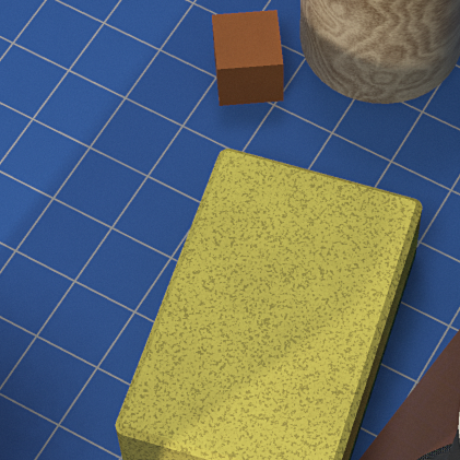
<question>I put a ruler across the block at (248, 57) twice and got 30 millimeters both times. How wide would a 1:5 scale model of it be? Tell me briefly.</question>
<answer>That comes to 6 millimeters.</answer>
